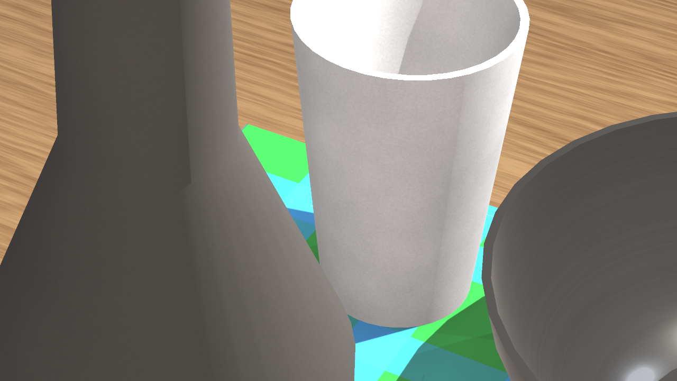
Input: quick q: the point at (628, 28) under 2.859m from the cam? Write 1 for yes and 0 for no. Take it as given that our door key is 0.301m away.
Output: 1
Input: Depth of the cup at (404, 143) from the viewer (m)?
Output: 0.56
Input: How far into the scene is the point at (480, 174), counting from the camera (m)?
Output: 0.584
